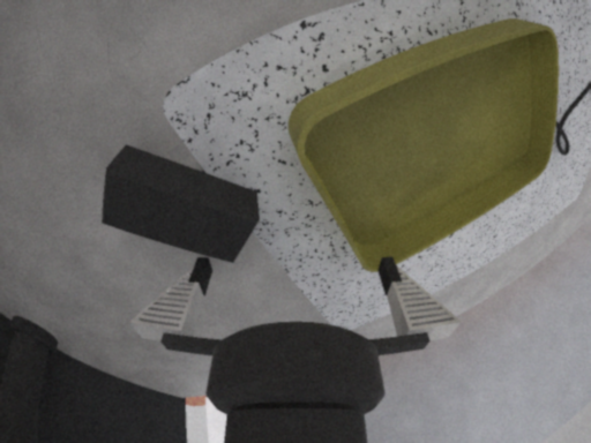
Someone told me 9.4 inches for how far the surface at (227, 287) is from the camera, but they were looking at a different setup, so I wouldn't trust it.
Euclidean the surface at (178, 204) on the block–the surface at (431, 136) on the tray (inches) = 5.7
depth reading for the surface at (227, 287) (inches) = 7.9
